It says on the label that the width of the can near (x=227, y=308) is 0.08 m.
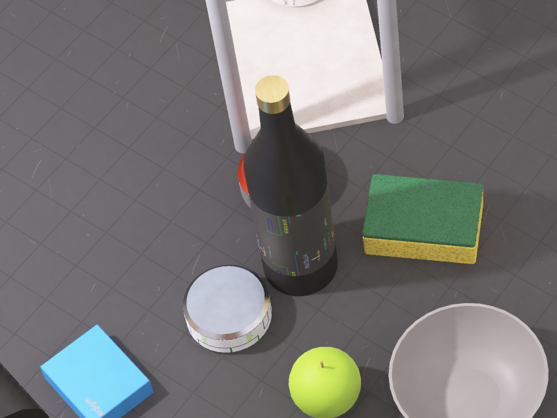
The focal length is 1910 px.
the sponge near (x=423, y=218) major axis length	0.11 m.
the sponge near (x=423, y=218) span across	0.08 m.
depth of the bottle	1.7 m.
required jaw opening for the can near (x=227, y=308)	0.08 m.
